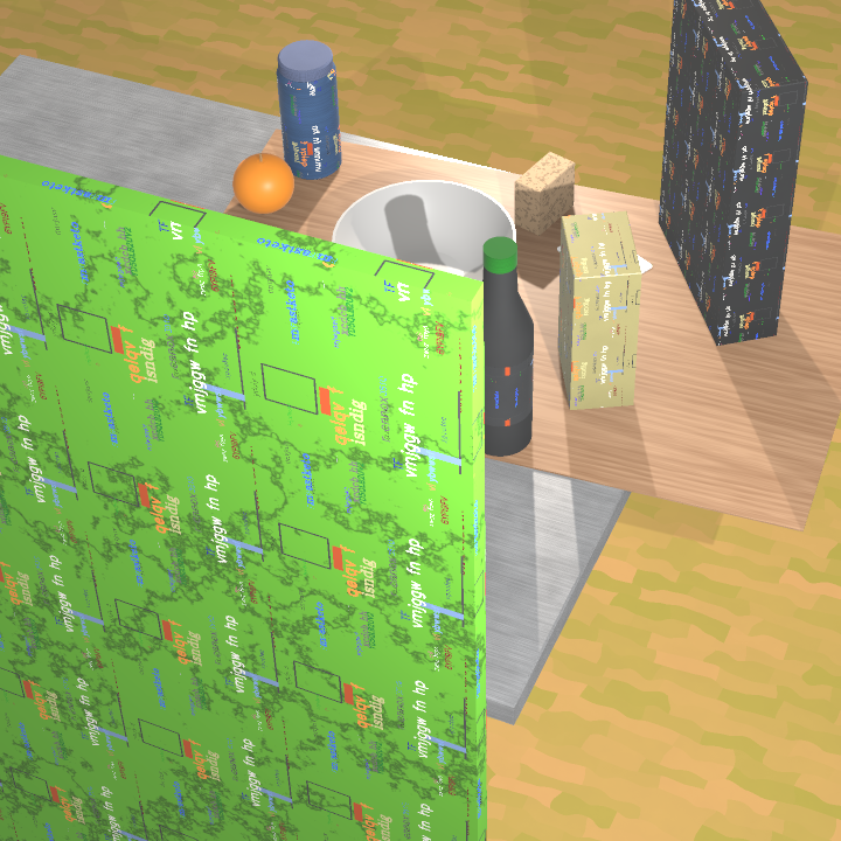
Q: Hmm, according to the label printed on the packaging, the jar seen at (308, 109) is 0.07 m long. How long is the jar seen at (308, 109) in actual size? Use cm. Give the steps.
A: Actual span = 7.0 cm (as stated)
So the length is 7.0 cm.
